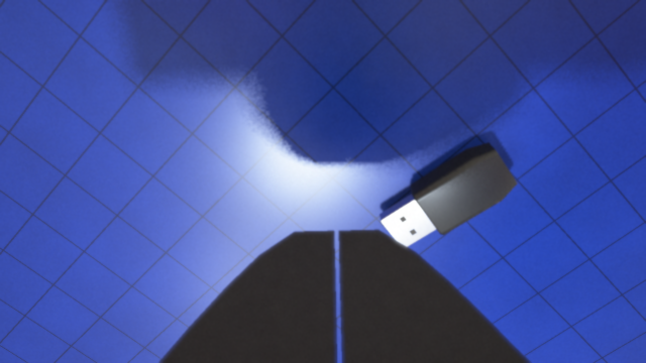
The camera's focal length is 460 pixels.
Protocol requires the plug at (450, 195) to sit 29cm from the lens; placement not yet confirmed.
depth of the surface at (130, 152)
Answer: I'd say 14cm.
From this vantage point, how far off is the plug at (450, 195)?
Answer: Maybe 13cm.
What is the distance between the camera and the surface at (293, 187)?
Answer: About 14cm.
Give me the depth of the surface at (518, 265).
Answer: Roughly 15cm.
